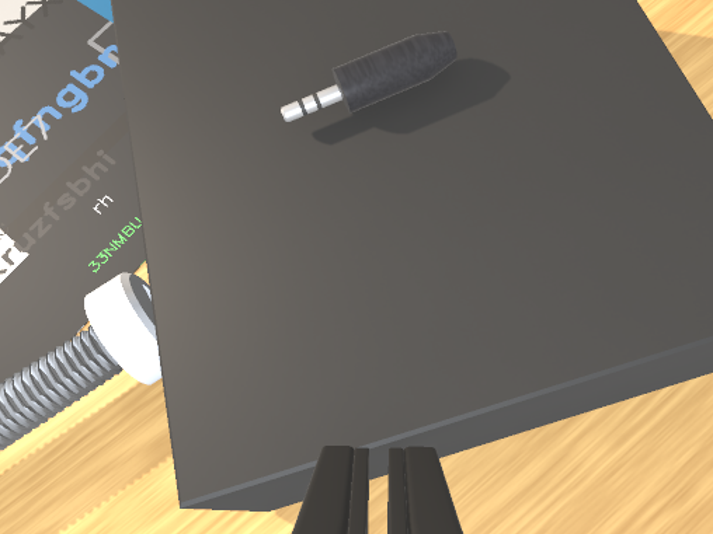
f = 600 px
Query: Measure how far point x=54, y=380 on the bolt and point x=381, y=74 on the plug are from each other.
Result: 4.6 inches
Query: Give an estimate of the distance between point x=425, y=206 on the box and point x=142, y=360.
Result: 3.4 inches
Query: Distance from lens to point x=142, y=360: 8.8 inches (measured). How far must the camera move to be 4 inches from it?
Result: 4.8 inches
